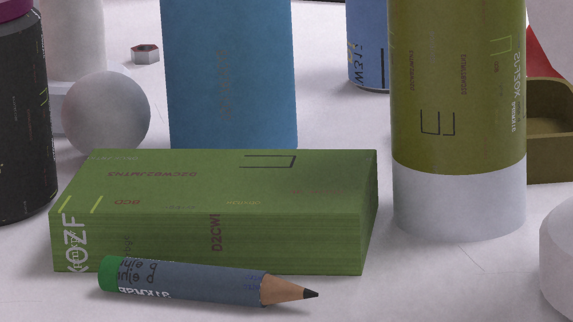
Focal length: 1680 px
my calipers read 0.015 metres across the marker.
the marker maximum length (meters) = 0.097
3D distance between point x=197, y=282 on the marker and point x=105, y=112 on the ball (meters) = 0.174
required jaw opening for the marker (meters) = 0.015
